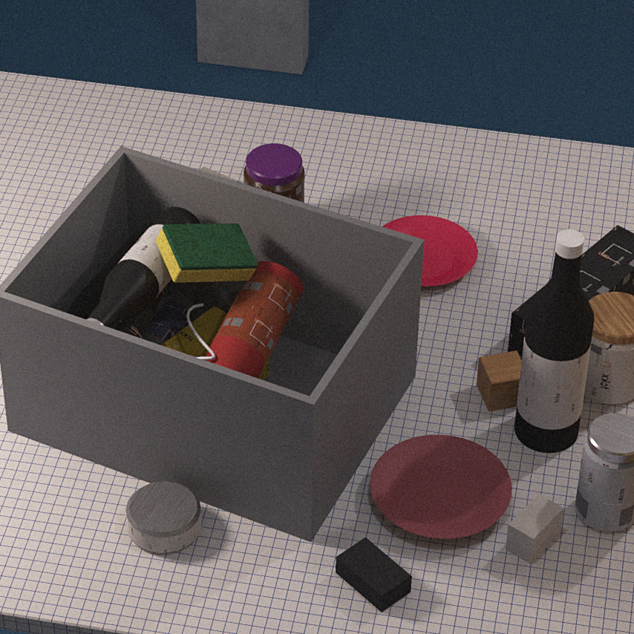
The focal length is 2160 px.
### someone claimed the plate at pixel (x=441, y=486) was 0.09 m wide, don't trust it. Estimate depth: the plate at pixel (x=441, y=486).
~2.5 m

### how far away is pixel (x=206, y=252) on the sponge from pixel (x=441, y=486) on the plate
~0.38 m

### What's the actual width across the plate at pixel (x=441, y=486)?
~0.16 m

